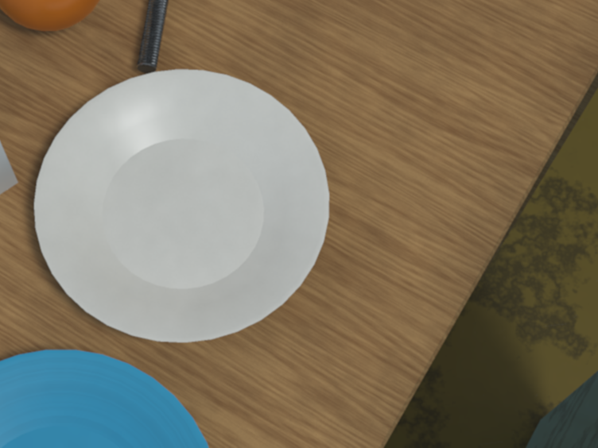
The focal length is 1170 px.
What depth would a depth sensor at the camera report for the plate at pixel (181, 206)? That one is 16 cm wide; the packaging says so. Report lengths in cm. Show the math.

Real size = 16.0 cm (given)
Endpoints: (34, 205), (328, 205)
Size in the image = 328 - 34 = 294 px
Depth = focal length * real size / size in the image = 1170 * 16.0 / 294 = 63.7 cm
